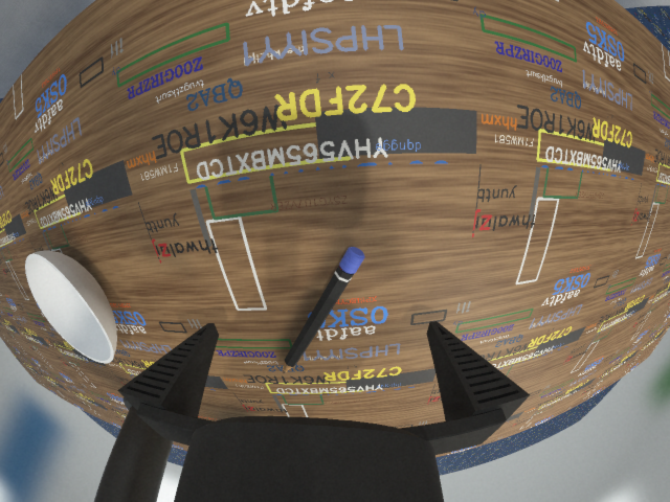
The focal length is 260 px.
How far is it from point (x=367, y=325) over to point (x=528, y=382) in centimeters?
around 22.2 centimetres

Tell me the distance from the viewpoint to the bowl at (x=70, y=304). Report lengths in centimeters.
around 14.3 centimetres

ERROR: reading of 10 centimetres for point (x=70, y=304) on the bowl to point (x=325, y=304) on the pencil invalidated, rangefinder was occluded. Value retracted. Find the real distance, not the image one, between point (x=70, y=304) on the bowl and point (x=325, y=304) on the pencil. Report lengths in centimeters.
around 22.9 centimetres

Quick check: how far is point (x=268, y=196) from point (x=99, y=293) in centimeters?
around 14 centimetres

